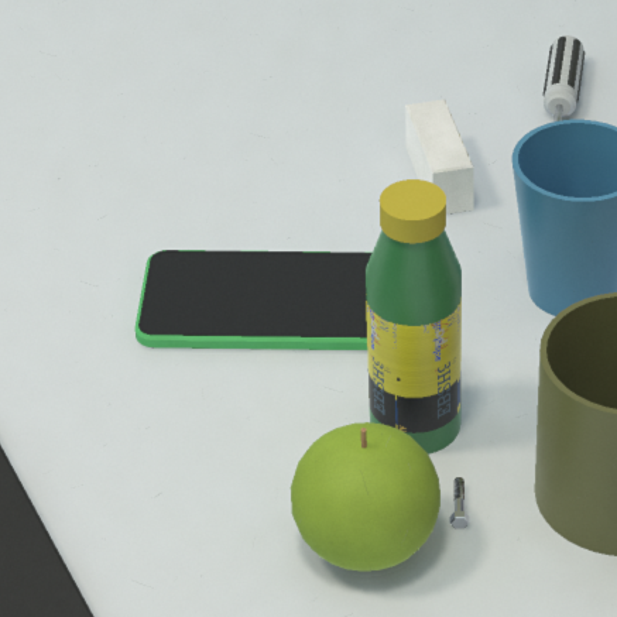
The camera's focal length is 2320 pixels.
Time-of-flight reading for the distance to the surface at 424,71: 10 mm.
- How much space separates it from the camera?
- I think there's been a mix-up: it looks like 1353 mm, not 10 mm.
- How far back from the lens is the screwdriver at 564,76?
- 1311 mm
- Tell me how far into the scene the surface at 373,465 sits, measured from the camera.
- 1020 mm
